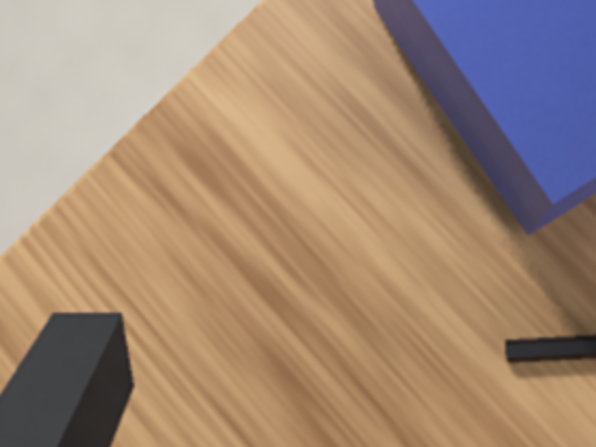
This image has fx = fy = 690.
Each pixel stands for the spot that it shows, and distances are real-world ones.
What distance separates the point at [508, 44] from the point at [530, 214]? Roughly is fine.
1 inch
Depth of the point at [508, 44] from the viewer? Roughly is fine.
4 inches
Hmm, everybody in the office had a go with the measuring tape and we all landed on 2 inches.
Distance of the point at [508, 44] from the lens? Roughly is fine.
2 inches
